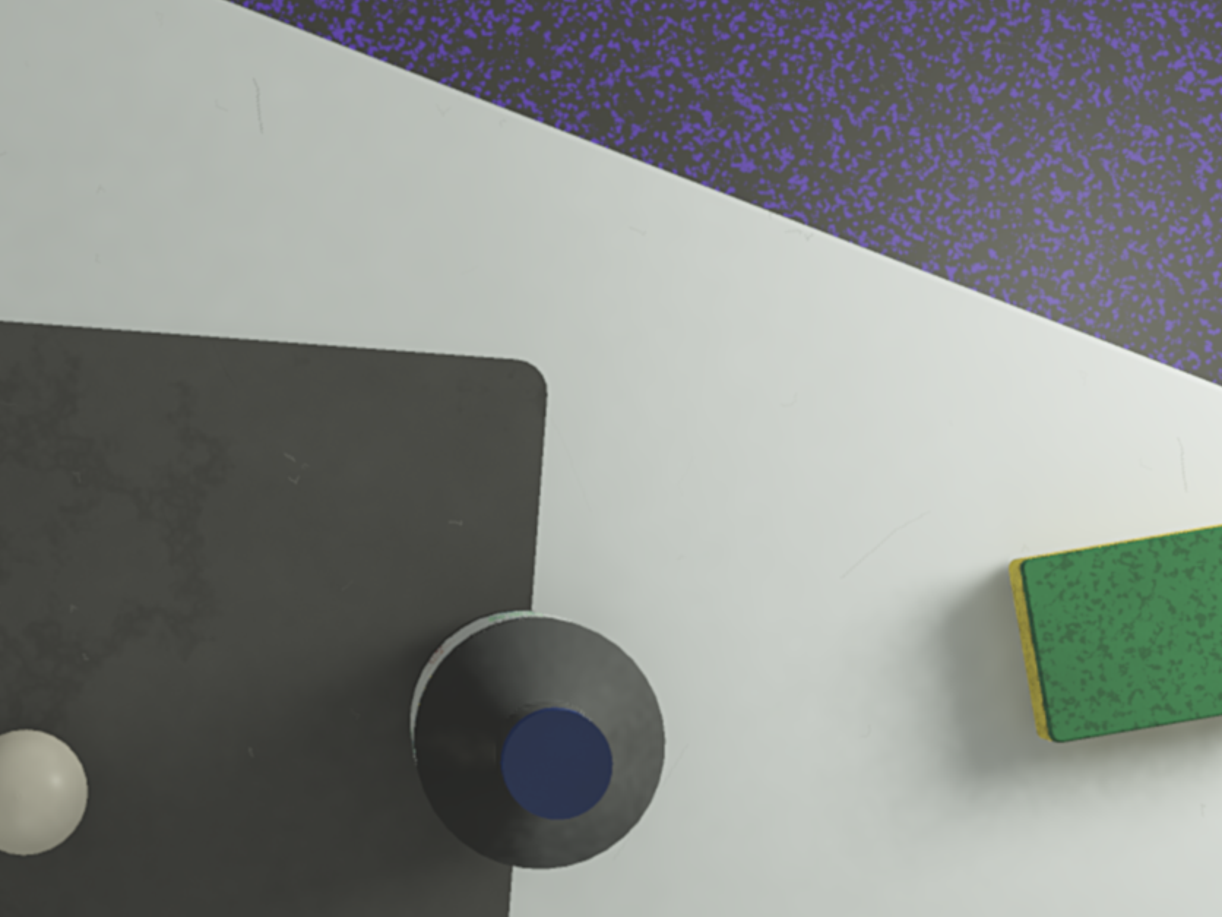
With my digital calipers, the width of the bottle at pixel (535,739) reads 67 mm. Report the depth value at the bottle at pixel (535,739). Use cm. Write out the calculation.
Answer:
Actual size ≈ 6.7 cm (from the question)
Edge pixels: (412, 740), (664, 740)
Size in the image = 664 - 412 = 252 px
Focal length ≈ 3810 px
Depth = focal length * actual size / size in the image = 3810 * 6.7 / 252 = 101.3 cm
